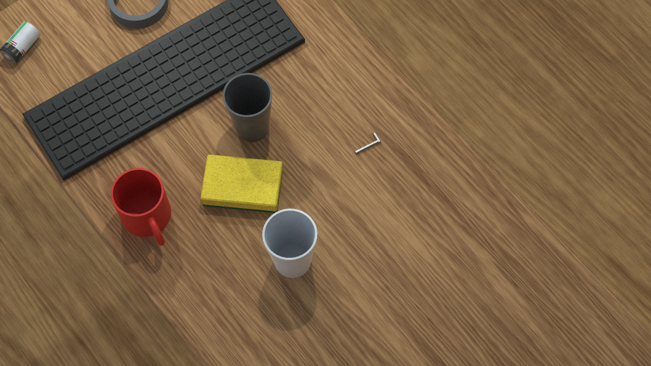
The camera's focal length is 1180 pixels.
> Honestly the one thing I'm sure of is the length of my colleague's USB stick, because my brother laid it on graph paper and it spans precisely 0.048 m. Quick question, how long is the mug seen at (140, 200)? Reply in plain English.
It's 0.1 m long.
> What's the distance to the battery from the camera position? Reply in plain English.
It's 1.85 m away.
